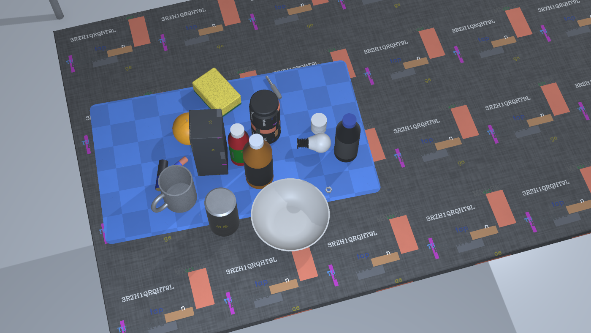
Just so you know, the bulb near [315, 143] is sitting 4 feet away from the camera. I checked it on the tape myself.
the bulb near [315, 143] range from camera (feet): 4
